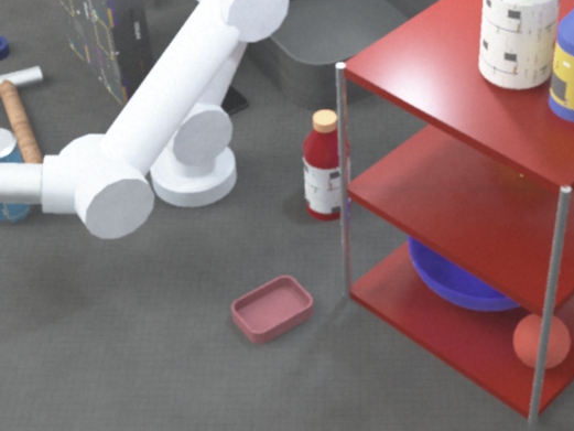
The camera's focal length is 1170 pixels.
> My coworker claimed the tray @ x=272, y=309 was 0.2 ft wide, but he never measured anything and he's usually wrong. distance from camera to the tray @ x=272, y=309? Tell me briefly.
It's about 4.8 ft away.
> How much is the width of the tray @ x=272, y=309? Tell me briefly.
0.3 ft wide.
